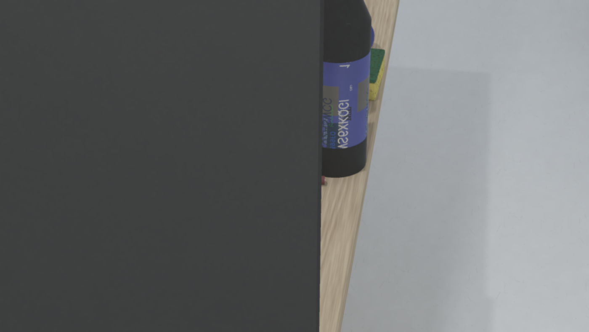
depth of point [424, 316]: 2.11 m
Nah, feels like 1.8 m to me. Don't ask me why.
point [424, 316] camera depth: 2.11 m
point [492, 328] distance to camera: 2.08 m
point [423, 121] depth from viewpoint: 2.7 m
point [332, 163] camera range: 1.37 m
